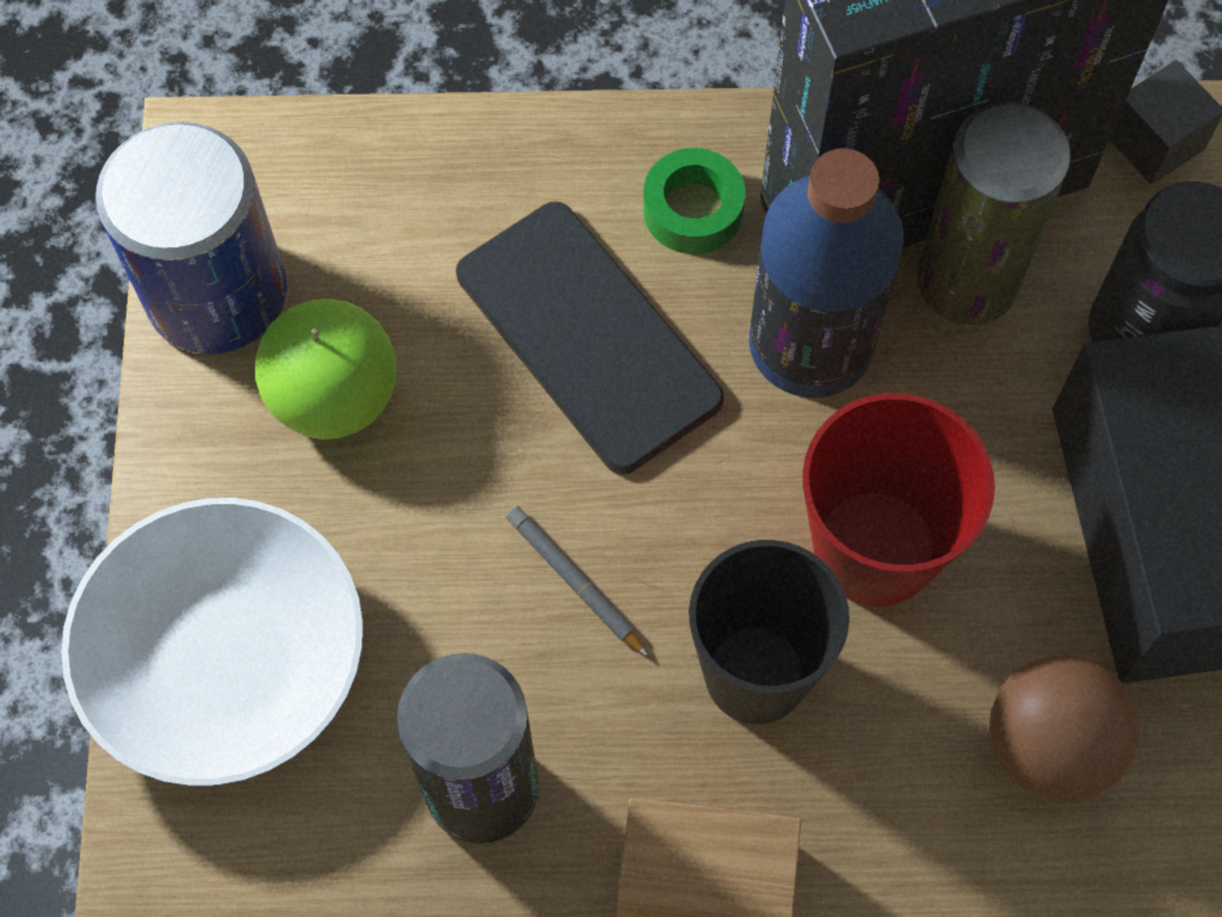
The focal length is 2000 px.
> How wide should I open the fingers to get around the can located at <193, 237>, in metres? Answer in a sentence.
In reality, the can located at <193, 237> is 0.07 metres wide.
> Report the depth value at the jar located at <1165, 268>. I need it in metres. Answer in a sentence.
The z-distance from the camera to the jar located at <1165, 268> is 0.92 metres.
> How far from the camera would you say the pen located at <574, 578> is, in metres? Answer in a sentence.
The pen located at <574, 578> sits 0.97 metres from the camera.
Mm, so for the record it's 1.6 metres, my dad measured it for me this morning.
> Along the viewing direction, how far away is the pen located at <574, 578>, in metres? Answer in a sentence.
Seen from the camera, the pen located at <574, 578> lies at a depth of 1.6 metres.
